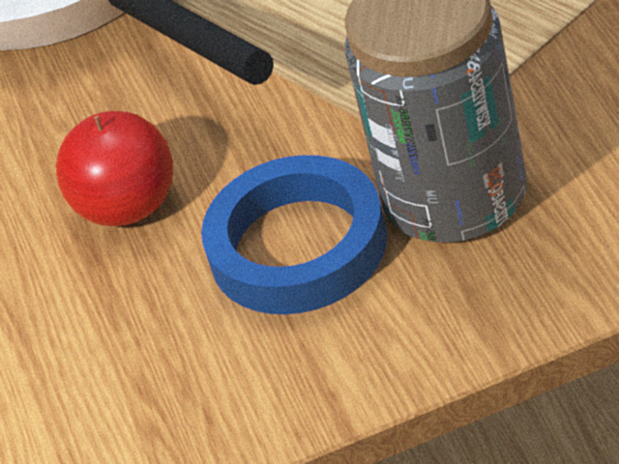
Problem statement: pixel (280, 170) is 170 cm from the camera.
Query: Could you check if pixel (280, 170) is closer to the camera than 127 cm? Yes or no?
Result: No
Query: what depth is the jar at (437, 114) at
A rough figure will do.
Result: 155 cm
